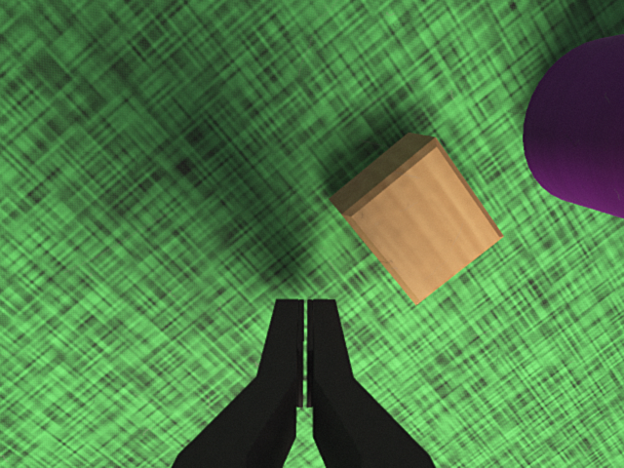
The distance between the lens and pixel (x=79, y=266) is 0.121 metres.
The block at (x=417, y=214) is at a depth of 0.106 metres.
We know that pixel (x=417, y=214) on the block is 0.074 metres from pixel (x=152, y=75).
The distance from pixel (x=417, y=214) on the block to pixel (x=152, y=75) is 0.074 metres.
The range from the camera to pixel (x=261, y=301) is 0.131 metres.
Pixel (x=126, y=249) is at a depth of 0.122 metres.
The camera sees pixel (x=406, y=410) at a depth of 0.149 metres.
